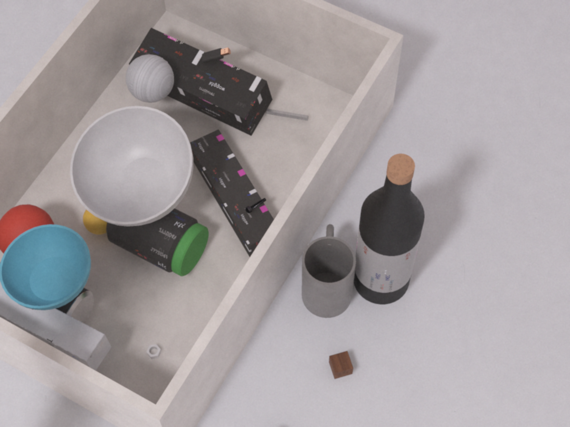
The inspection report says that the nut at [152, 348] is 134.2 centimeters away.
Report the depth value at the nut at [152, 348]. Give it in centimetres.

134.2

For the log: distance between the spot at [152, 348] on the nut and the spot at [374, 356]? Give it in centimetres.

28.9

